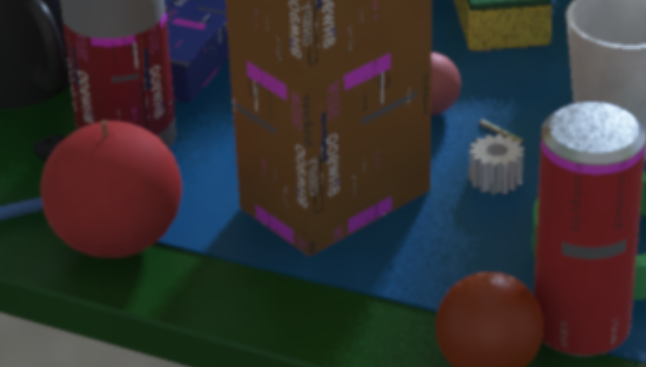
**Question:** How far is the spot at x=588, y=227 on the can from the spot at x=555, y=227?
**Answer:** 1.9 centimeters

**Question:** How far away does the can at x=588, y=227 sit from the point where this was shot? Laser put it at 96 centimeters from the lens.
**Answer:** 96 centimeters

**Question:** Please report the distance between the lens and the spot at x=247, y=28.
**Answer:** 104.3 centimeters

